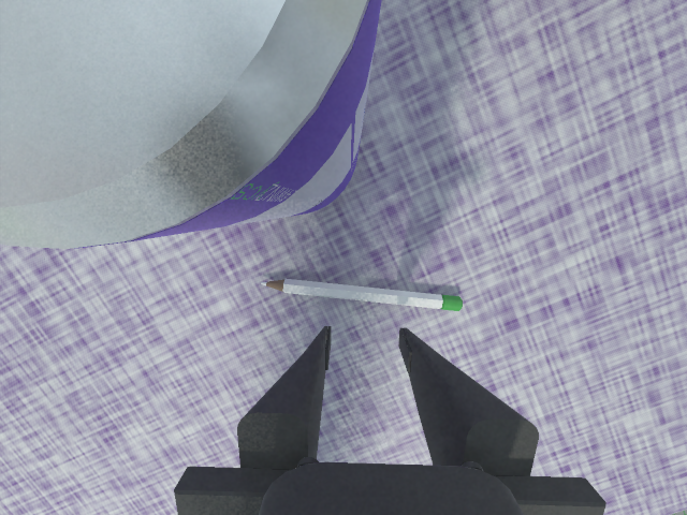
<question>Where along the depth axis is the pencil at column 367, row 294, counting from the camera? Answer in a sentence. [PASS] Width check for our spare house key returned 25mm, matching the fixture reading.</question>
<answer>The range from the camera to the pencil at column 367, row 294 is 141mm.</answer>
